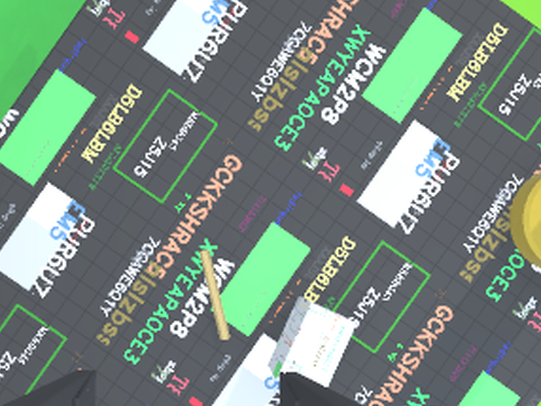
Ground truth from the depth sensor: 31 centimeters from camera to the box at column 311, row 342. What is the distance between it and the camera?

31 centimeters

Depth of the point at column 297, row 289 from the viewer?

~35.1 centimeters

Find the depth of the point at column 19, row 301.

~31.8 centimeters

